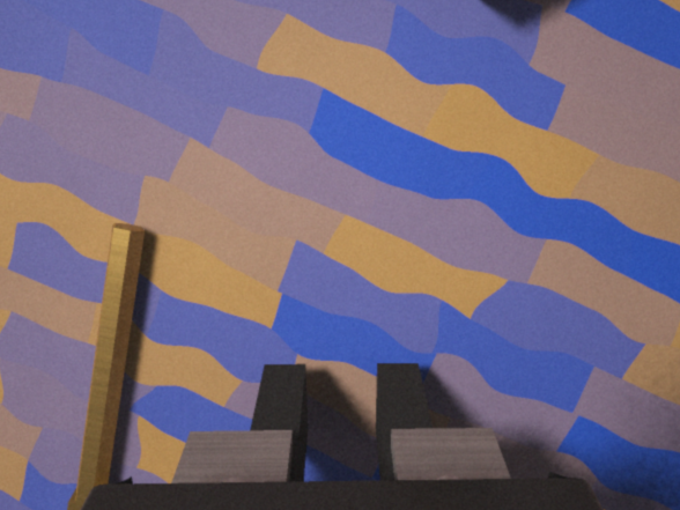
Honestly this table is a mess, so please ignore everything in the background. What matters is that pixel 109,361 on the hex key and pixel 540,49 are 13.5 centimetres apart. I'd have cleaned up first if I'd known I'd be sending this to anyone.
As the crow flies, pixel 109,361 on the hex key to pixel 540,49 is 13.5 centimetres.
